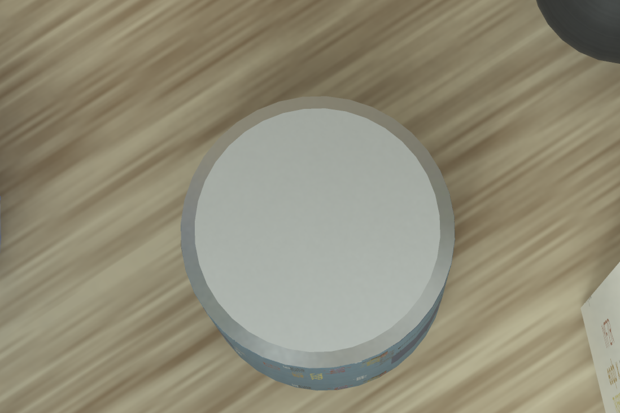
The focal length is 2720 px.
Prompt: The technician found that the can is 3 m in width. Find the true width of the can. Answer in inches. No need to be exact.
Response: 3 m can't be right. It looks like about 3 in.

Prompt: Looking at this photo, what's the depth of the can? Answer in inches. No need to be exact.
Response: approx. 29 in

